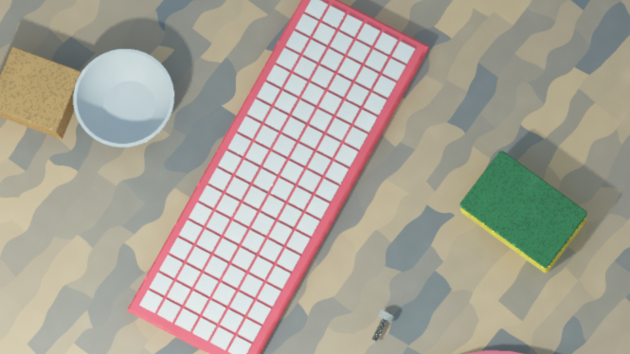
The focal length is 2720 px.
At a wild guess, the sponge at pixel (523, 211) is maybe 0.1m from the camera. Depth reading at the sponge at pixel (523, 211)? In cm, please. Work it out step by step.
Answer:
Real size: about 6.9 cm
Endpoints: (502, 240), (545, 182)
Size in the image = sqrt((545 - 502)^2 + (240 - 182)^2) = 72 px
Distance = focal length * real size / size in the image = 2720 * 6.9 / 72 = 260.7 cm
